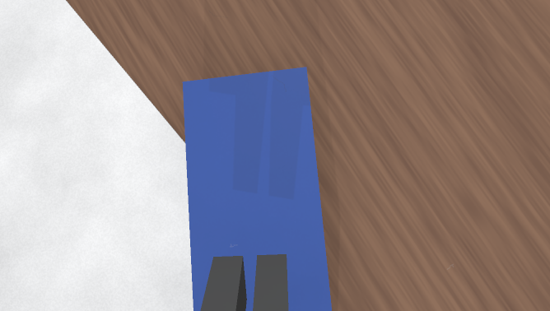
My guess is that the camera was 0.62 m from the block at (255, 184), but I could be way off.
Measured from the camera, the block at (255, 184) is 0.128 m away.
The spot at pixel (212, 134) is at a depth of 0.133 m.
